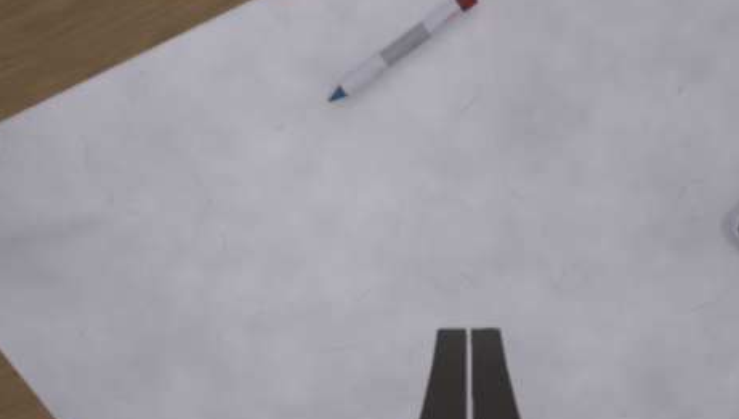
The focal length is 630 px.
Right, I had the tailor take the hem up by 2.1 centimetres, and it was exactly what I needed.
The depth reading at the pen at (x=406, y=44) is 30.9 centimetres.
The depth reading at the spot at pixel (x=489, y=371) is 9.9 centimetres.
